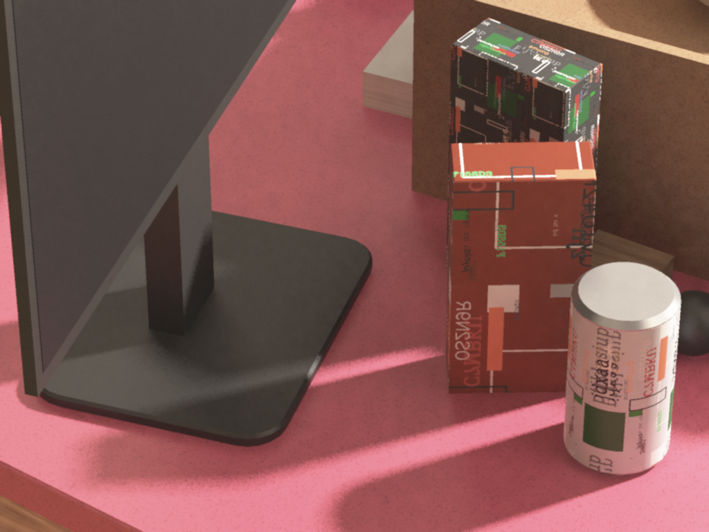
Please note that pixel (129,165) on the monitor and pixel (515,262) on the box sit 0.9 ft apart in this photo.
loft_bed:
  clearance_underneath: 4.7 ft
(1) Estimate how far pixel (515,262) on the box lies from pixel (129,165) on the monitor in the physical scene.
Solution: 0.9 ft
